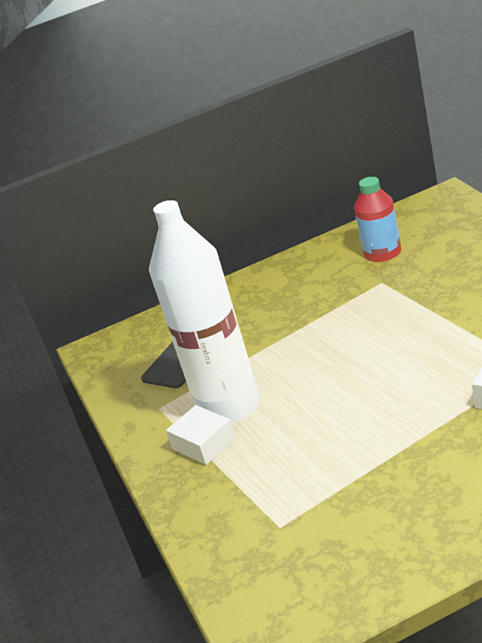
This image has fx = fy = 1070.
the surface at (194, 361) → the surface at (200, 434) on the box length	9.3 cm
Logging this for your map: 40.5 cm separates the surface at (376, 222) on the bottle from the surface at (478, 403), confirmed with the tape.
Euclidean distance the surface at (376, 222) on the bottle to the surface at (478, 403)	40.5 cm
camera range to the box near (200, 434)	136.9 cm
